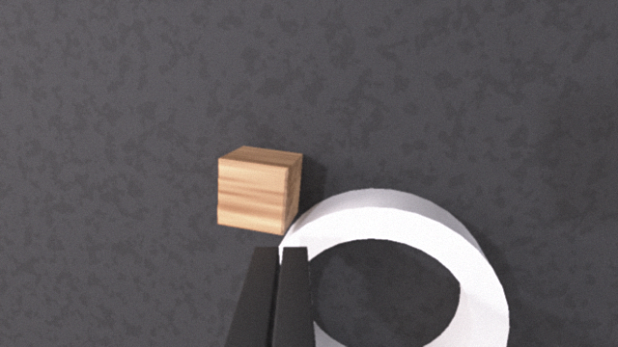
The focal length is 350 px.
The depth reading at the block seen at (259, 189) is 13.7 cm.
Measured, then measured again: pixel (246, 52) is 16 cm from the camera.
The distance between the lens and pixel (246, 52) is 16 cm.
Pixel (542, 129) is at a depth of 14.5 cm.
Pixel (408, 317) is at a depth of 17.9 cm.
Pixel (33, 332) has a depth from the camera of 23.5 cm.
